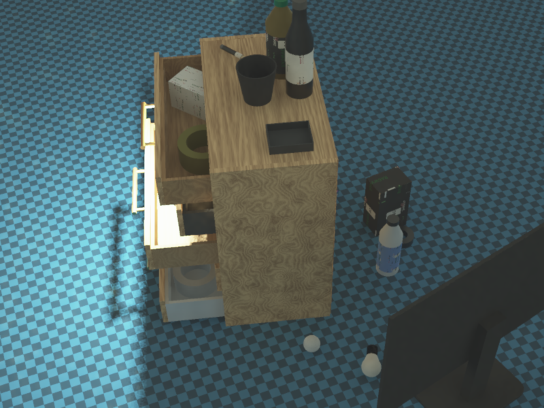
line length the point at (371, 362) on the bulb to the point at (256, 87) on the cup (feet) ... 2.2
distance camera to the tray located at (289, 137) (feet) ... 5.5
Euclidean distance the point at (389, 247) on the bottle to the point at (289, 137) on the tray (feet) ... 1.6
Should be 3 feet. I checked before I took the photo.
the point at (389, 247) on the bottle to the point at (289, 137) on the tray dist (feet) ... 3
